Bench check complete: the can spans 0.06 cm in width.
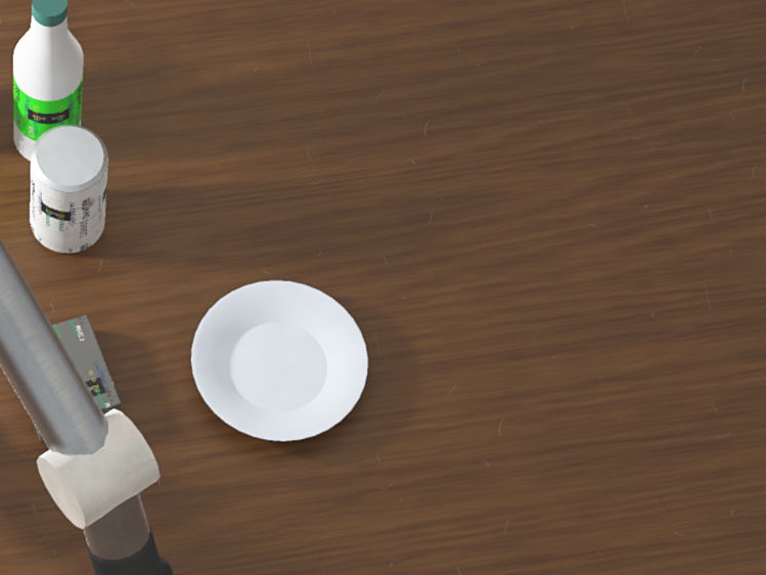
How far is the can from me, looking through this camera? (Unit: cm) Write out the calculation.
0.06 cm can't be right, so I'll go by the picture.
True span ≈ 6.4 cm
Opposite edges: (31, 189), (105, 189)
Span in pixels = 105 − 31 = 74 px
Focal length ≈ 3310 px
Distance from the camera = focal length × true span / span in pixels = 3310 × 6.4 / 74 = 286.3 cm
